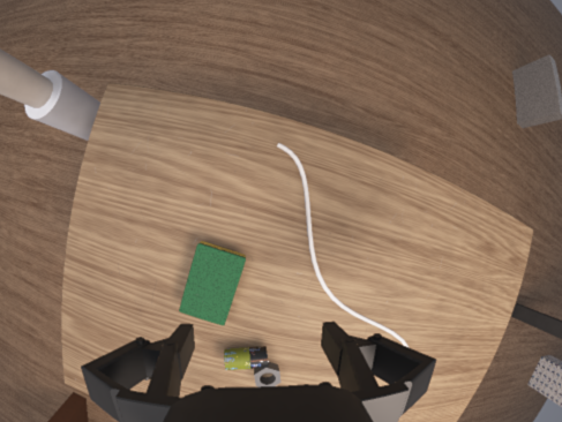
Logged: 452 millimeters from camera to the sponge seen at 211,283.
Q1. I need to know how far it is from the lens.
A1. 452 millimeters

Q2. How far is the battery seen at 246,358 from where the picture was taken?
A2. approx. 458 millimeters

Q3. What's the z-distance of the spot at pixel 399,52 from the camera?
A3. approx. 1611 millimeters

